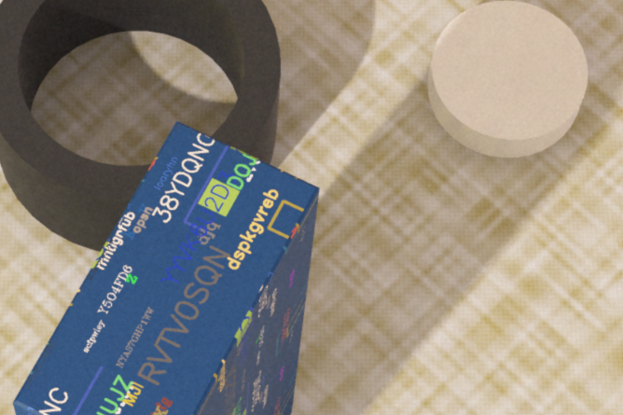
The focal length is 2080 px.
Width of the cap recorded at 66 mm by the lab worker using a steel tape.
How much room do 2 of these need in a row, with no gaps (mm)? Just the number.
132
